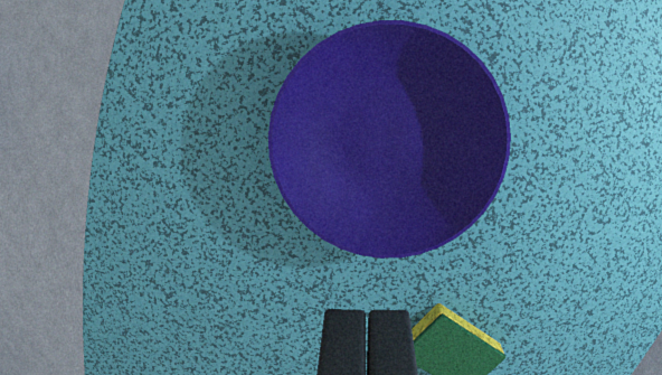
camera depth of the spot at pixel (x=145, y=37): 13.1 inches
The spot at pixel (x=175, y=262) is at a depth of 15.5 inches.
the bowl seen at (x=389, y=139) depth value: 13.5 inches
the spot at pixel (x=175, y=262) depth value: 15.5 inches
